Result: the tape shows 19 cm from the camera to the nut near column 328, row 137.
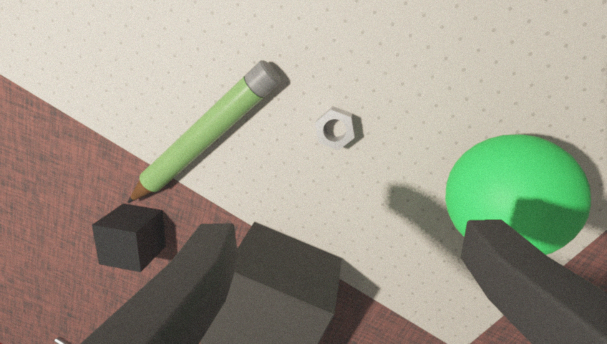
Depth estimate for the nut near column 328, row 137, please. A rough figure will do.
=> 19 cm
